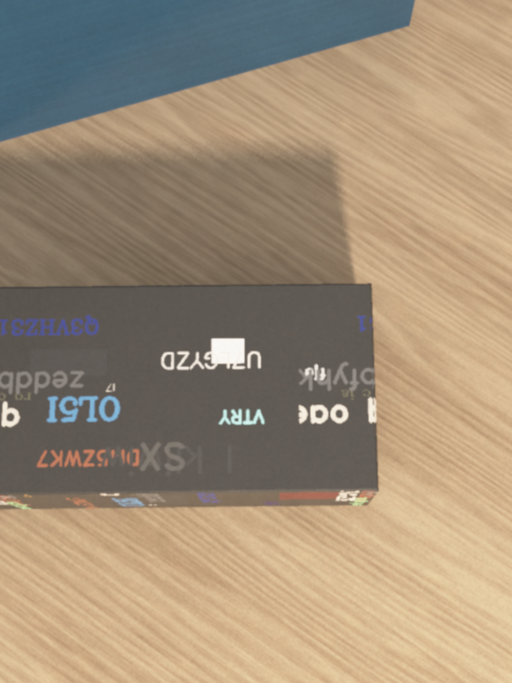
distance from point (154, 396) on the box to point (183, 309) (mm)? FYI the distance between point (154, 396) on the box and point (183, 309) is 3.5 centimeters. 35mm, as you mentioned.
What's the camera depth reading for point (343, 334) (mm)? The depth is 367mm.
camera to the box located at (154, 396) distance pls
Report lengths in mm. The depth is 362mm.
